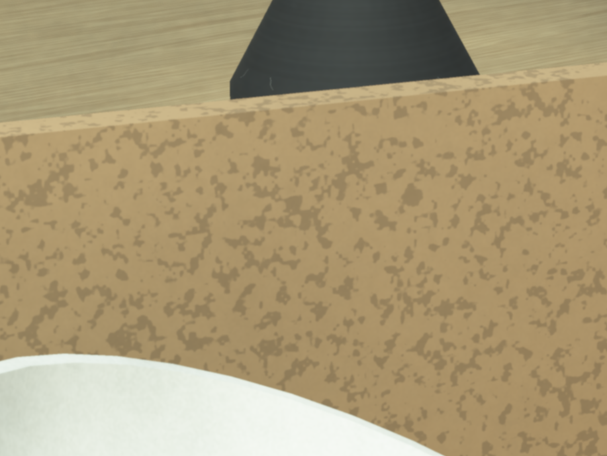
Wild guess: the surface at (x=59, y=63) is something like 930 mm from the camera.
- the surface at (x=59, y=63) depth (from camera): 1239 mm
